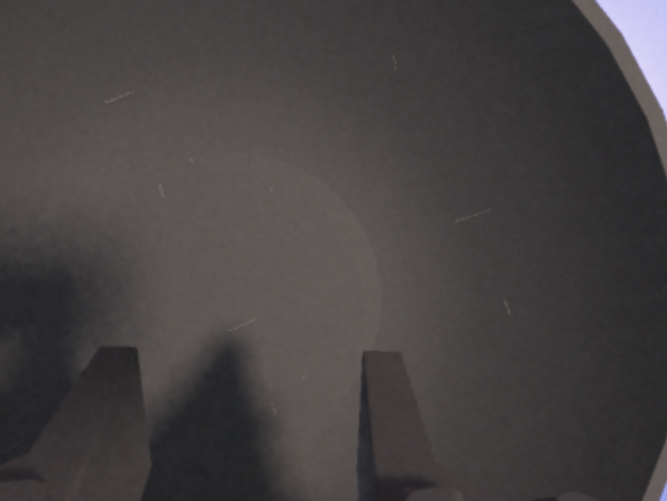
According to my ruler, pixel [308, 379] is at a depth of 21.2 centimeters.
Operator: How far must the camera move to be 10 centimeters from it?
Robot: 11.2 centimeters
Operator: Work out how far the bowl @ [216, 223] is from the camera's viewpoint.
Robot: 20.8 centimeters
